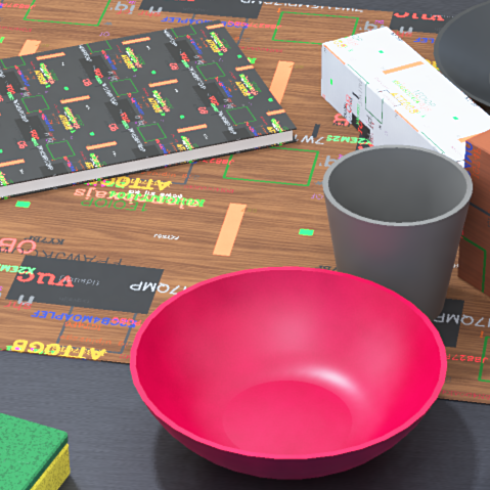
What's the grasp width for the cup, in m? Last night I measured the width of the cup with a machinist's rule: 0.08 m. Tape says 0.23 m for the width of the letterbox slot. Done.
0.08 m
